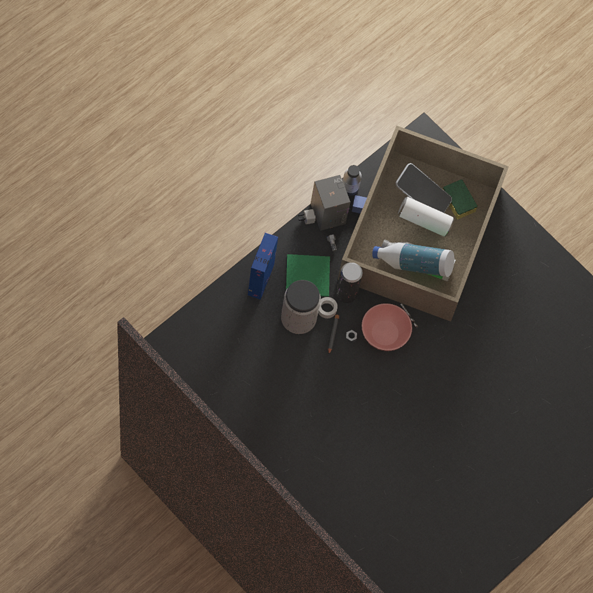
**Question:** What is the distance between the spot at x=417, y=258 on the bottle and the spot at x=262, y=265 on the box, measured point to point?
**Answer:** ~0.38 metres

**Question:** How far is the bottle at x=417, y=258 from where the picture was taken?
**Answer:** ~4.96 metres

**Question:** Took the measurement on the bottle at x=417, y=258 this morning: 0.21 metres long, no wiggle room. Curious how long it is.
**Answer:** 0.21 metres

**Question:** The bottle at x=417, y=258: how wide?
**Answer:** ~0.07 metres

